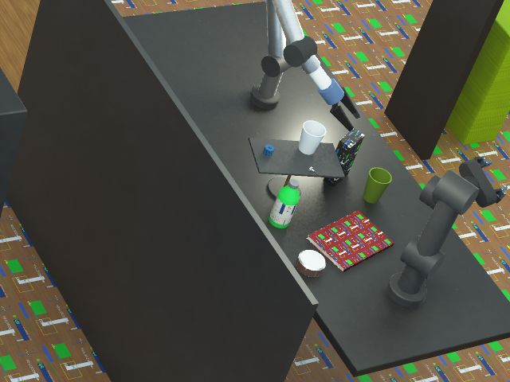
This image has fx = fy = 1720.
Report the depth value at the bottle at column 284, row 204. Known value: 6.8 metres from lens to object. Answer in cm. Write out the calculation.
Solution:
Depth ≈ 680.0 cm, as given
So the depth is 680.0 cm.
